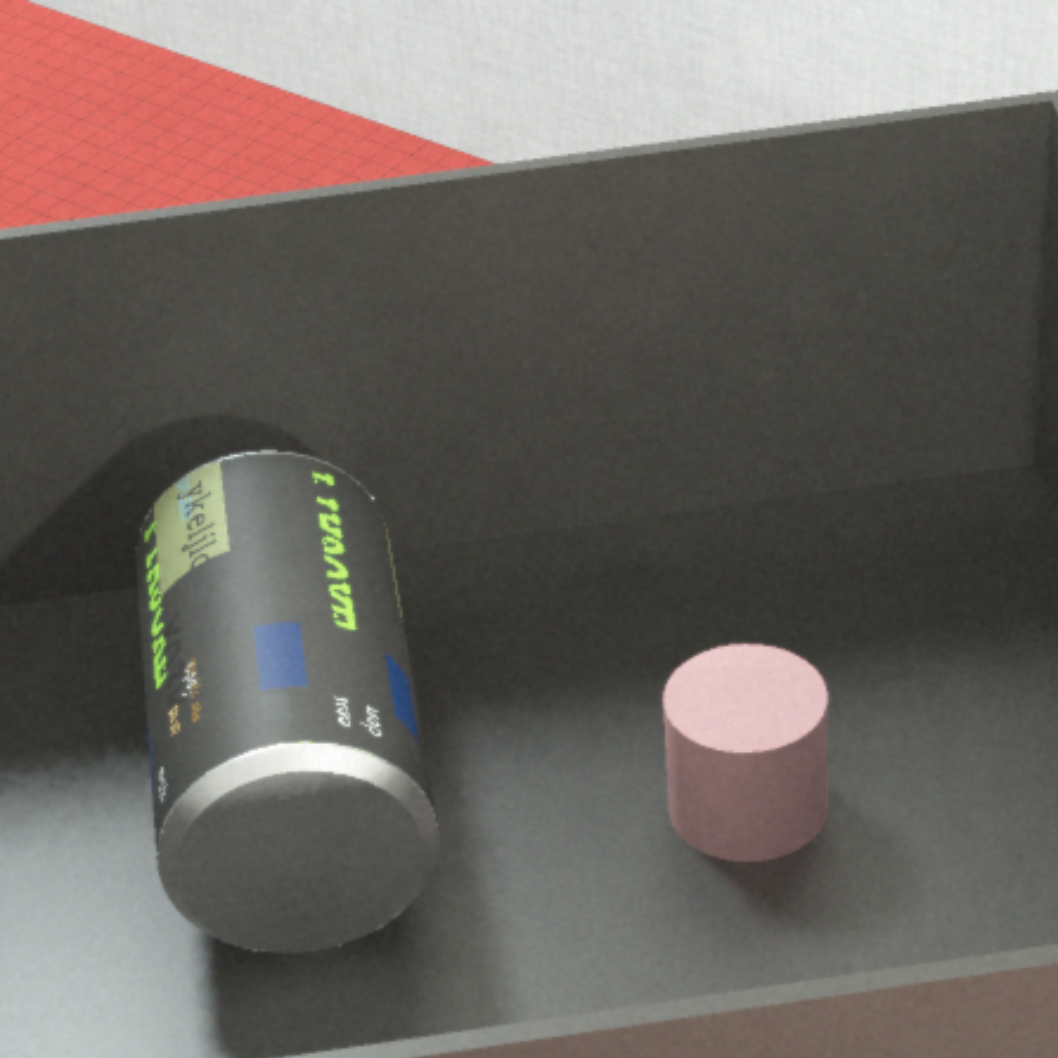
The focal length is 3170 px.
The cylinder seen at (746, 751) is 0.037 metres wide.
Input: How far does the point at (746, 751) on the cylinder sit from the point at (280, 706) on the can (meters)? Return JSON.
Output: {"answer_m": 0.107}
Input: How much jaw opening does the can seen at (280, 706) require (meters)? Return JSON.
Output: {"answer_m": 0.061}
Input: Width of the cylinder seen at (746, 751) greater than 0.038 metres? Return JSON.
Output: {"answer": false}
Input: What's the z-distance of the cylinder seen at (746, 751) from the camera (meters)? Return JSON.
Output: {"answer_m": 0.72}
